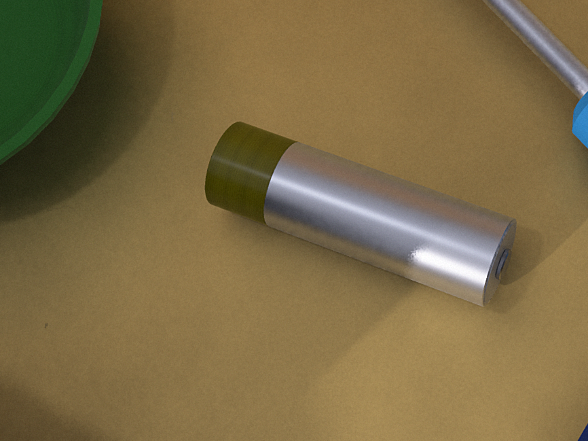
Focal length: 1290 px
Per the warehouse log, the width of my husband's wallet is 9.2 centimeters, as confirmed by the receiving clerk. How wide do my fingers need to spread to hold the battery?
2 centimeters
